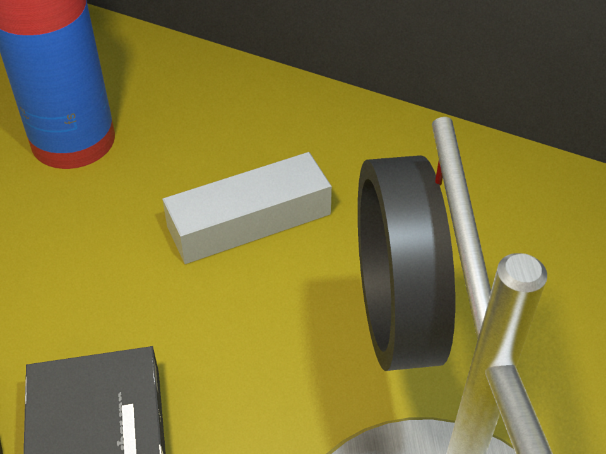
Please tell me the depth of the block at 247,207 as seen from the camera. 546mm.
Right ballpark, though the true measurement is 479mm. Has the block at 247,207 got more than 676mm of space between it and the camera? No.
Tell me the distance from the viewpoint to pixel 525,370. 443mm.
